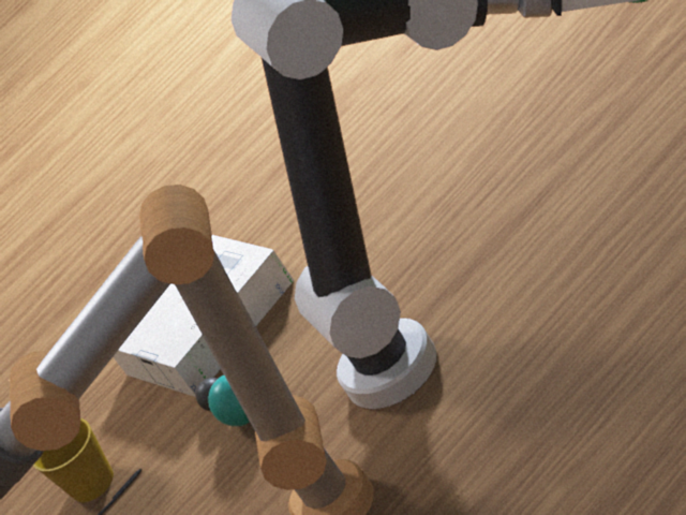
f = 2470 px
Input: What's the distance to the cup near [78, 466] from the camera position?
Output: About 307 cm.
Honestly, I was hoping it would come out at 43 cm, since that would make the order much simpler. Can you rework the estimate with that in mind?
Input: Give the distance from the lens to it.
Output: About 307 cm.
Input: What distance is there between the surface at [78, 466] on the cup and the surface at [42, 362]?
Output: About 44 cm.
